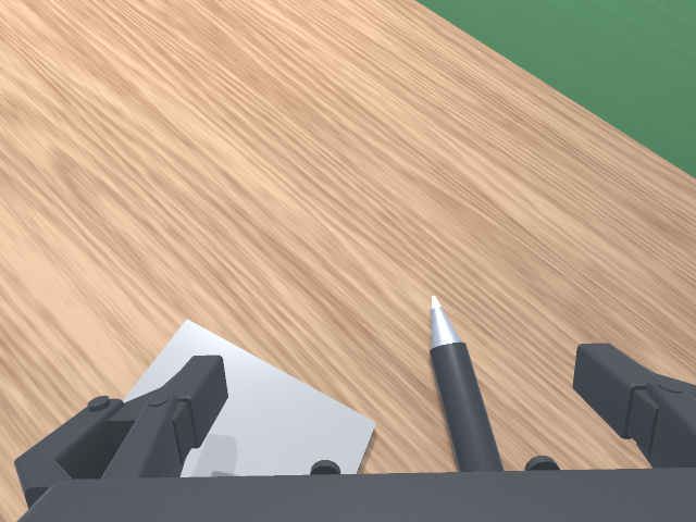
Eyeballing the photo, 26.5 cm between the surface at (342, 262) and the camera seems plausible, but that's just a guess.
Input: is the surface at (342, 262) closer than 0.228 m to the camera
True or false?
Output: true
